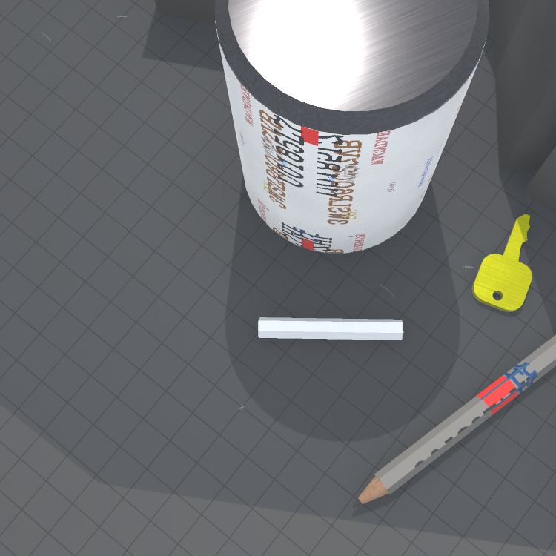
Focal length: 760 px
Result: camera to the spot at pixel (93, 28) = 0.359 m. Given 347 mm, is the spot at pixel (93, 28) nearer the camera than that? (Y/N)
N.
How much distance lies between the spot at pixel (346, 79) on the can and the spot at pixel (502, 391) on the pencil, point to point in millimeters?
Around 147 mm.
